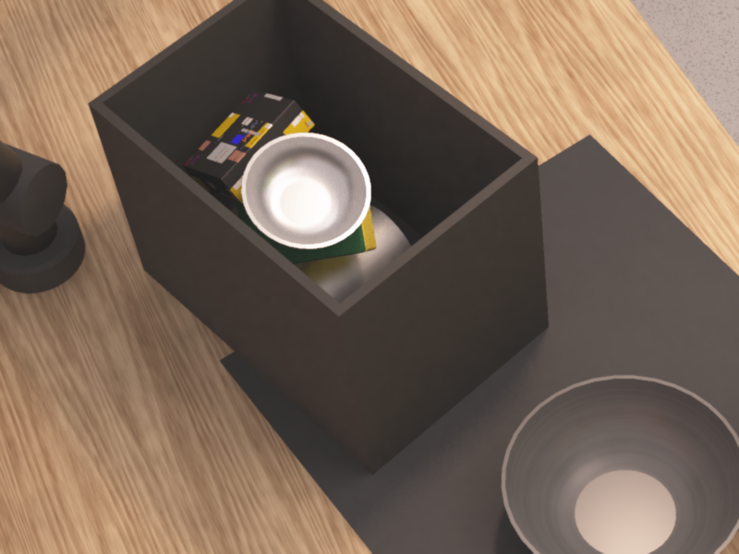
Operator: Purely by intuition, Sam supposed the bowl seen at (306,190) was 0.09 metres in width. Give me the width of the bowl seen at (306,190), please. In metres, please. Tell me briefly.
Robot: The span of the bowl seen at (306,190) from edge to edge is 0.1 metres.
